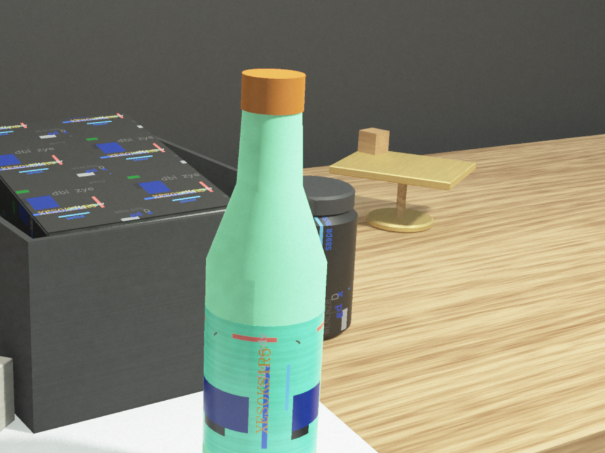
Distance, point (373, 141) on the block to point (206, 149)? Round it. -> about 27 centimeters
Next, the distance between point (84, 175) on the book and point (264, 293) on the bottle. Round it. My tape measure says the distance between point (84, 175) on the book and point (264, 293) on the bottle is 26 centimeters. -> 26 centimeters
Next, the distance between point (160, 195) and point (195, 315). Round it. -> about 8 centimeters
